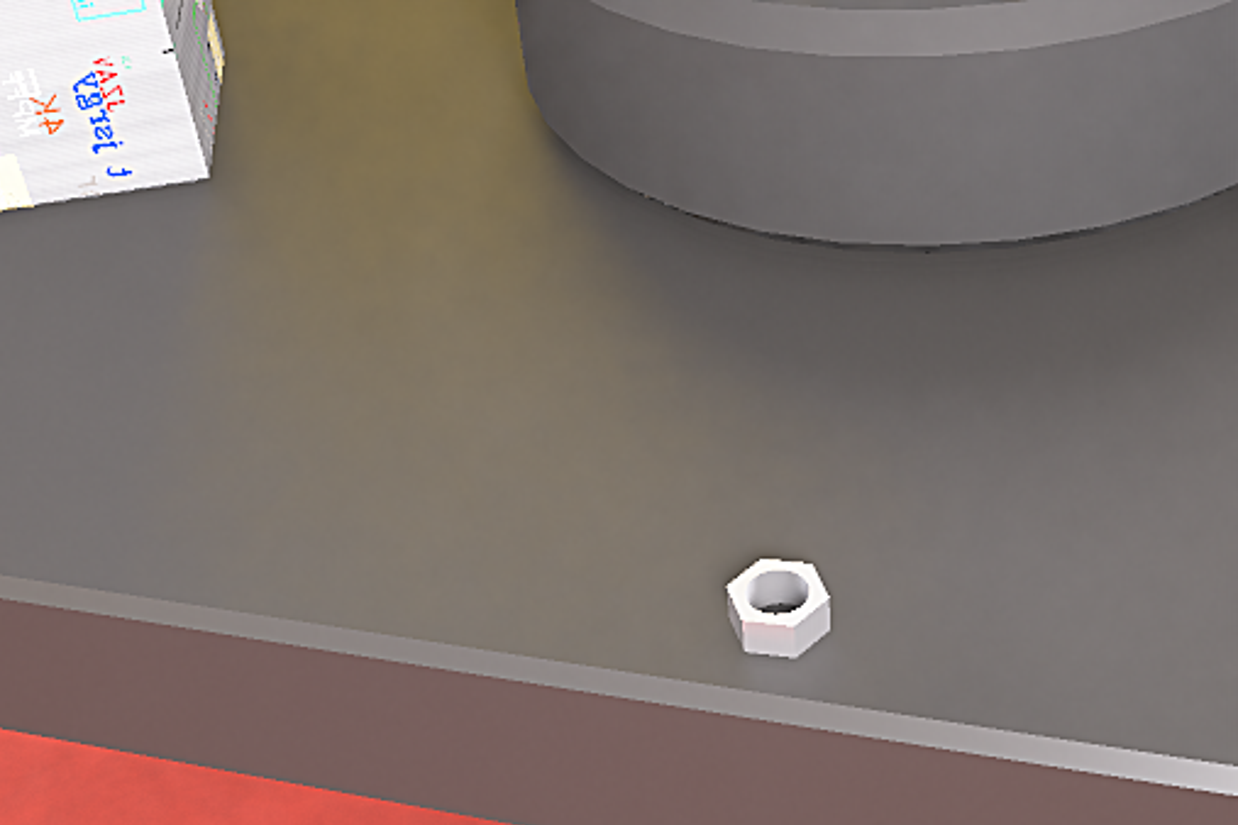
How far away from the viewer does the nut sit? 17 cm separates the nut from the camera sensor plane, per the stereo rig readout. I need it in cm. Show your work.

Distance from the camera ≈ 17.0 cm, as given
No estimate is needed, so the answer is 17.0 cm.
